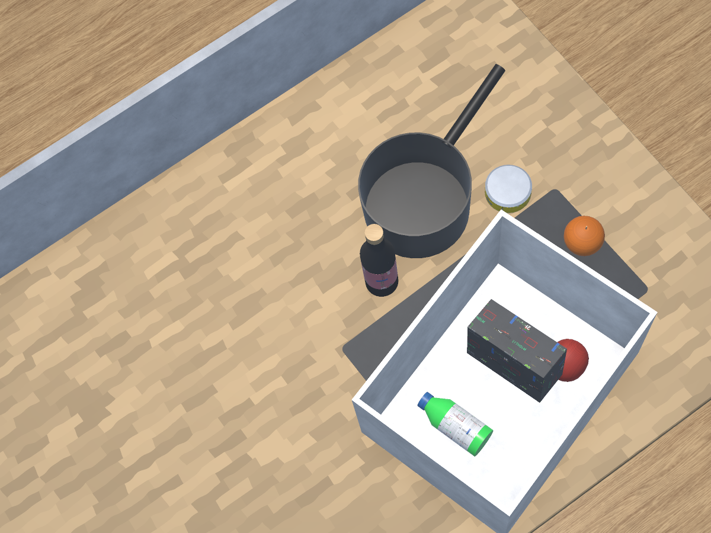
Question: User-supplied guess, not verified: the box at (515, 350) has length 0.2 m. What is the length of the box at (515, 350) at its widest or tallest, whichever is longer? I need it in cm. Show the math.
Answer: Depth ≈ 202.3 cm
Opposite edges: (473, 320), (558, 379)
Span in the image = sqrt((558 - 473)^2 + (379 - 320)^2) = 103 px
Focal length ≈ 1240 px
Physical span = depth * span in the image / focal length = 202.3 * 103 / 1240 = 16.8 cm
